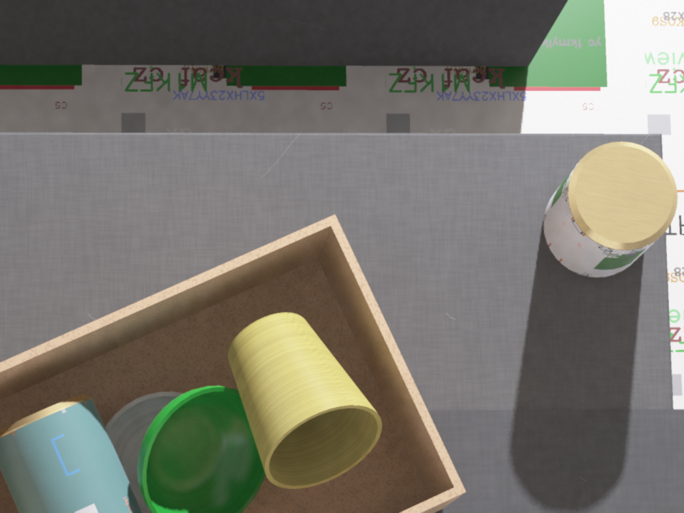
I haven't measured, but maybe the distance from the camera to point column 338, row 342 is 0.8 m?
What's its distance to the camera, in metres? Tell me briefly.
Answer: Maybe 1.8 m.
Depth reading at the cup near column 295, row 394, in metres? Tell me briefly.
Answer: Approximately 1.6 m.
